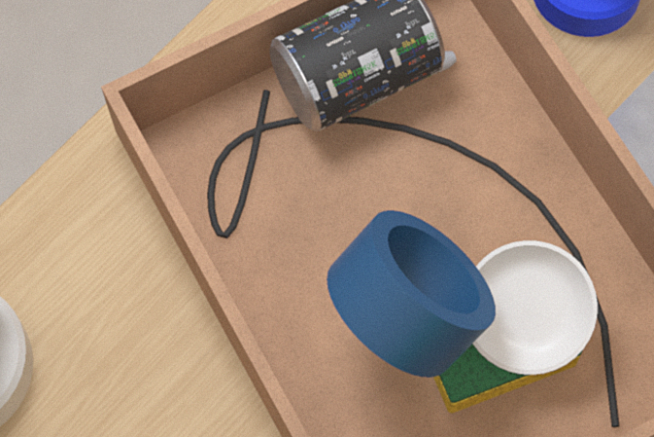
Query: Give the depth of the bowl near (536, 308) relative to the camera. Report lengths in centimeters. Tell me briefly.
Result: 104.4 centimetres.
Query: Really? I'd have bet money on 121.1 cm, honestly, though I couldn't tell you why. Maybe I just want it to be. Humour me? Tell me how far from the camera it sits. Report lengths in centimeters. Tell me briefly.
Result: Depth: 104.4 centimetres.
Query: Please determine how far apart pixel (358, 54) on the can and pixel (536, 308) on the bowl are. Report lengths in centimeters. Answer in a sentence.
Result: It comes to 21.7 centimetres.
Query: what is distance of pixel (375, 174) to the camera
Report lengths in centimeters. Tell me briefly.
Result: About 113.5 centimetres from the camera.
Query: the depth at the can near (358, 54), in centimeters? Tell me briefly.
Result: Looks like 108.1 centimetres.
